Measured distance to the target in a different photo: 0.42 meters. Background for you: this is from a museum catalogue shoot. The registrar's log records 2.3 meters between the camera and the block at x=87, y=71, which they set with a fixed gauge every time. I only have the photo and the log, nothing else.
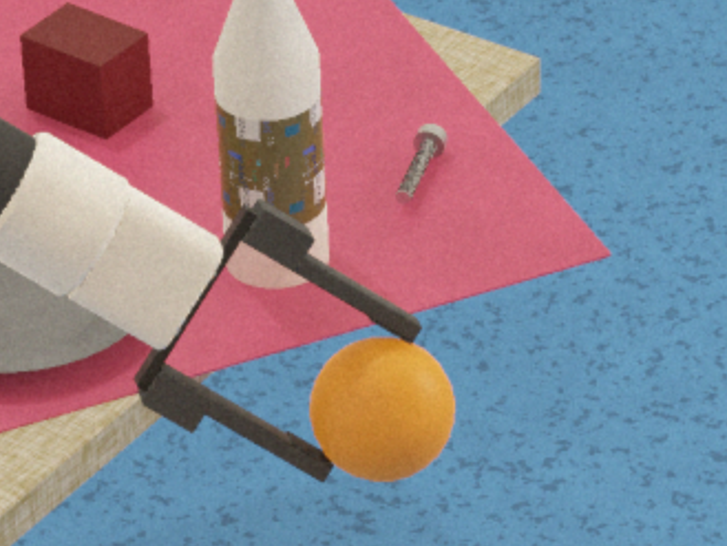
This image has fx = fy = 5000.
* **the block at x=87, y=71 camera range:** 2.3 meters
